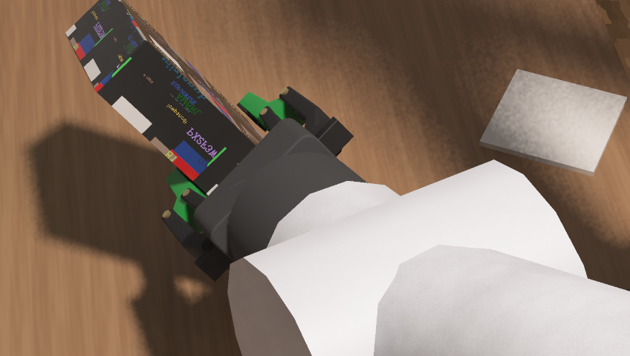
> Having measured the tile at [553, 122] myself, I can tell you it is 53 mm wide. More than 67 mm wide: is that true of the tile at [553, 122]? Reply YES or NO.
NO.
